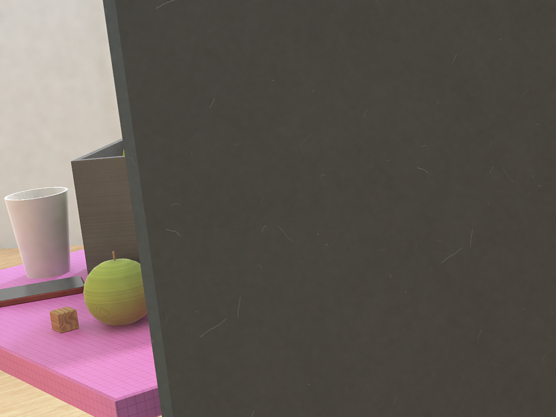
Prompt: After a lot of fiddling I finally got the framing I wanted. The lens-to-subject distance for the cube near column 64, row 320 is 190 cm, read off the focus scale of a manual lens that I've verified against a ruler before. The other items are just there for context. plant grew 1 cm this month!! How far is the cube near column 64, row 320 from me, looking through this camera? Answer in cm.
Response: 190 cm

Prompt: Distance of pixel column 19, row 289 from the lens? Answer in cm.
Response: About 217.9 cm

